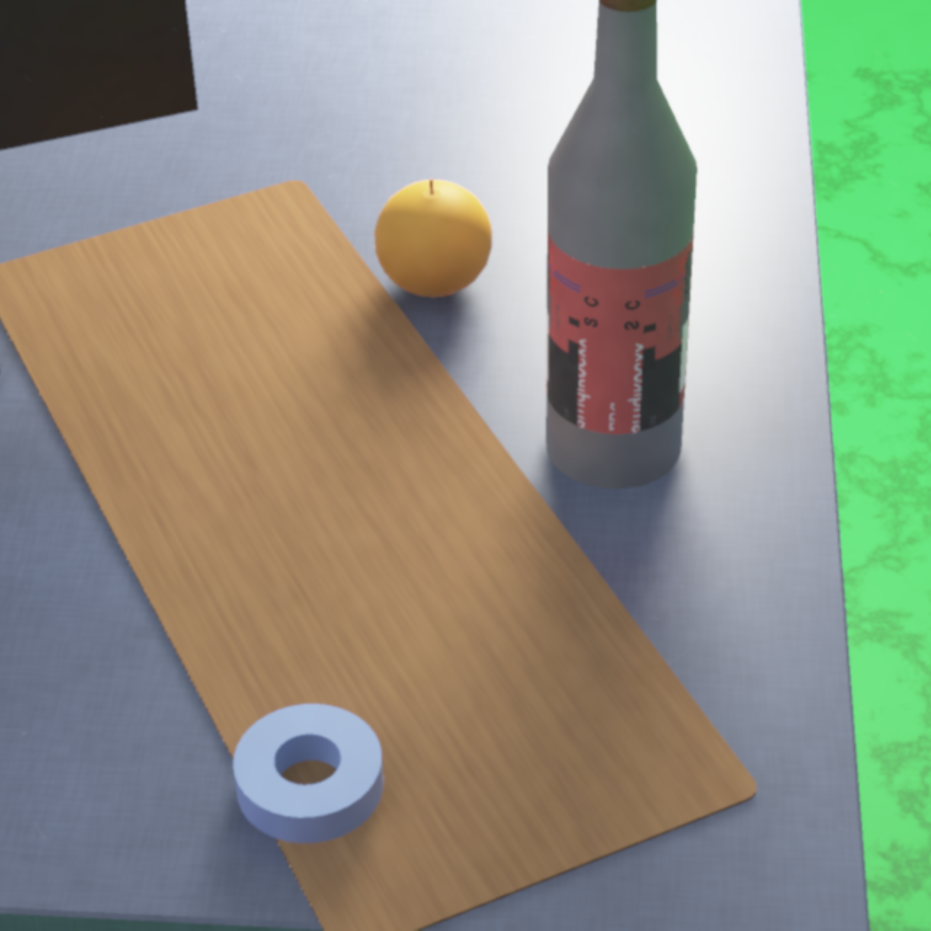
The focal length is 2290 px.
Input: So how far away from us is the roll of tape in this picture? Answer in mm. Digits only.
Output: 1067
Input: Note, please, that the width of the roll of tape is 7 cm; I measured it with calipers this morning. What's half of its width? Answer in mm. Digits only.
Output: 35
